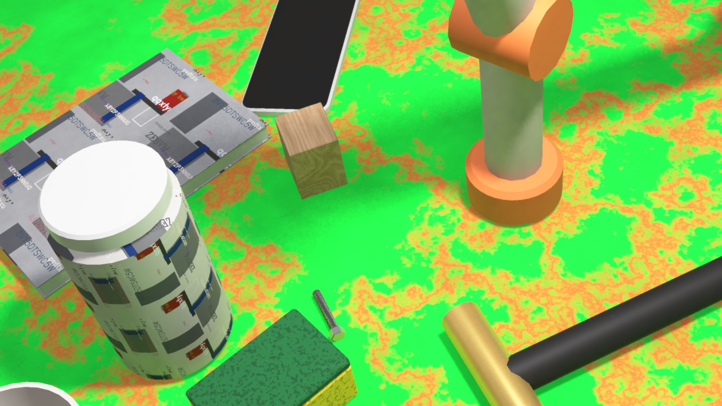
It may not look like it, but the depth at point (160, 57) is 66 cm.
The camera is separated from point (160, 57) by 66 cm.
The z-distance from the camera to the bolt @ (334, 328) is 50.1 cm.
